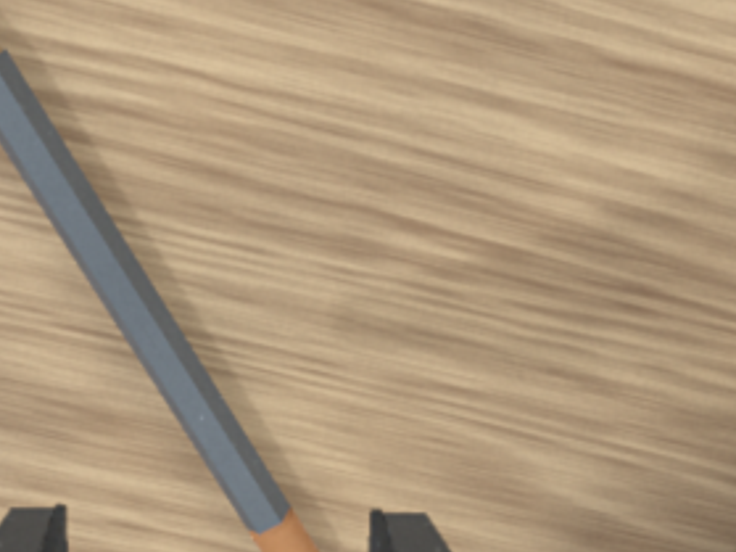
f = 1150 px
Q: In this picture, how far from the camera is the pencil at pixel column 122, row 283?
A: 183 mm
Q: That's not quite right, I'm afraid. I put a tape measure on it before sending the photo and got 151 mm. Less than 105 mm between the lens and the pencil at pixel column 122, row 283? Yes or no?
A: No
